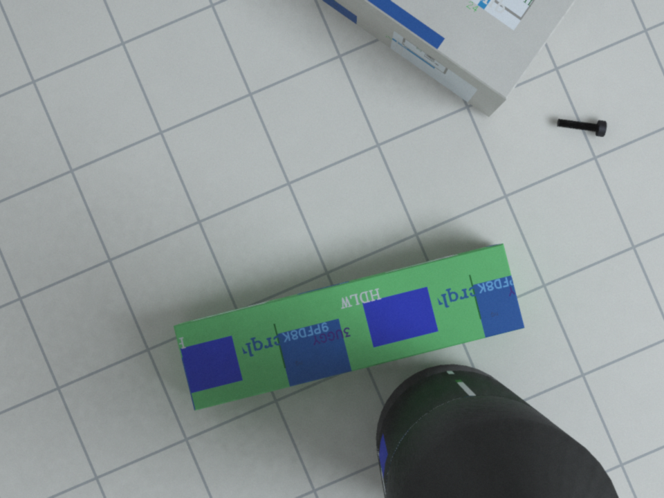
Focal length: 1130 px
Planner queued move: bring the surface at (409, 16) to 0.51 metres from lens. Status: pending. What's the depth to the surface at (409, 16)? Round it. 0.59 metres
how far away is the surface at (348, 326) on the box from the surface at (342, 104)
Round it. 0.13 metres
